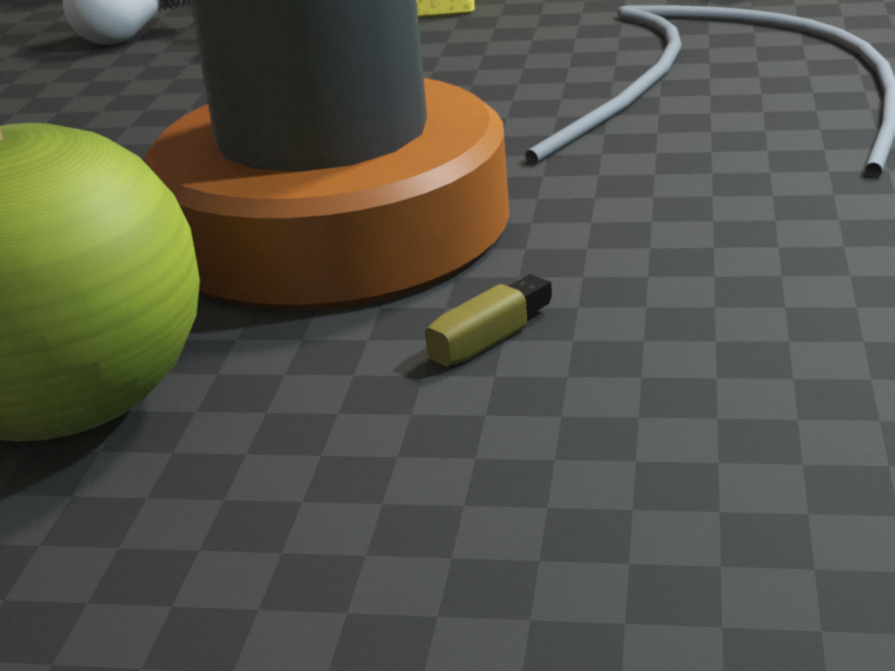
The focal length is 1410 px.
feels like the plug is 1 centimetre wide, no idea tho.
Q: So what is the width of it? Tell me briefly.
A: I'd say 1.3 centimetres.
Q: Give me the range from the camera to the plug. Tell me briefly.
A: About 37.1 centimetres from the camera.
